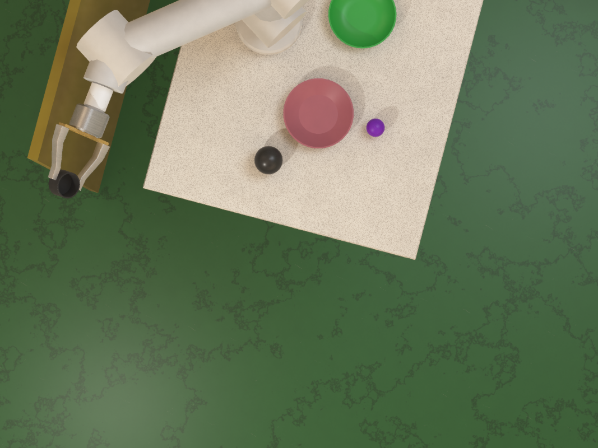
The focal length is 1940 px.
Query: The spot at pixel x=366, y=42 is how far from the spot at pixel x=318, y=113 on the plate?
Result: 0.17 m.
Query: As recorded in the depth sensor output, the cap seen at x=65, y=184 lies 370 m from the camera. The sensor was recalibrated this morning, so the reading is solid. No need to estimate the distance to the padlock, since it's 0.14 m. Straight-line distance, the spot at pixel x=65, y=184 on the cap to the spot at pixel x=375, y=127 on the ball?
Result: 0.65 m.
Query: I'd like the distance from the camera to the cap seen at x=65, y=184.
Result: About 3.6 m, going by the photo. Is 370 m a typo?
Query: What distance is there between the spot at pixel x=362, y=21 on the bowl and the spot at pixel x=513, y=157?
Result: 1.01 m.
